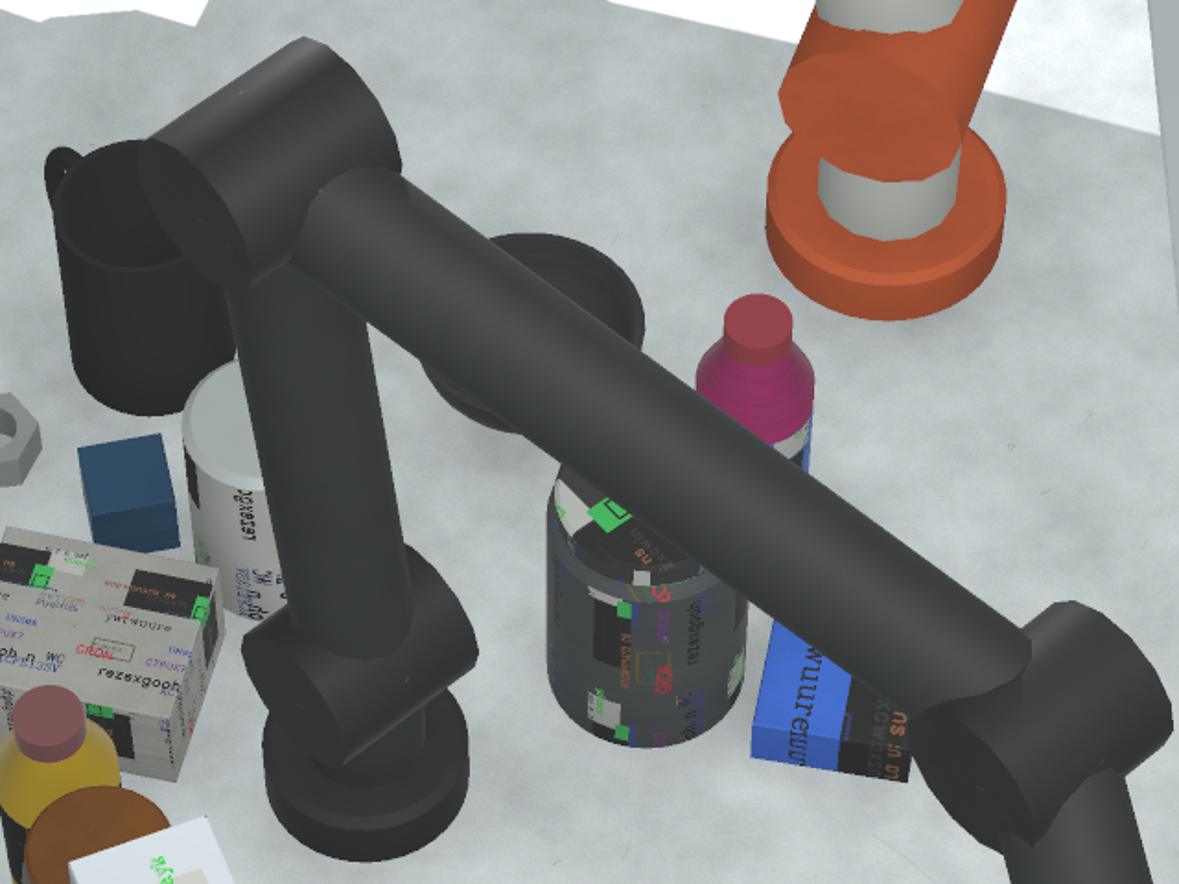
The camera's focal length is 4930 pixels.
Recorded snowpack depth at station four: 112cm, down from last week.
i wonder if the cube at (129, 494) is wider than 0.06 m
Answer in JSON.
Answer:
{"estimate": false}
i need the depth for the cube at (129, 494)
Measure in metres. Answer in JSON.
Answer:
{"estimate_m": 2.21}
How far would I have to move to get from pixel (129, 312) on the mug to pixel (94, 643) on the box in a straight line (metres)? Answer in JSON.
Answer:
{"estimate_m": 0.16}
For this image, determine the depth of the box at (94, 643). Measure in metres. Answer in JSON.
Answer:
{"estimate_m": 2.14}
